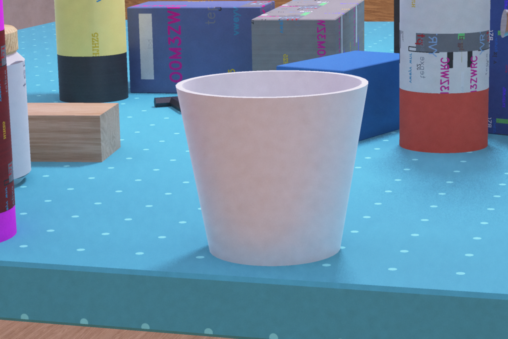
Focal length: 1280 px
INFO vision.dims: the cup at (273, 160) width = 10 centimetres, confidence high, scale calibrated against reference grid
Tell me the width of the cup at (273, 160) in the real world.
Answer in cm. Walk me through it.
Actual size = 10.0 cm (as stated)
Answer: 10.0 cm
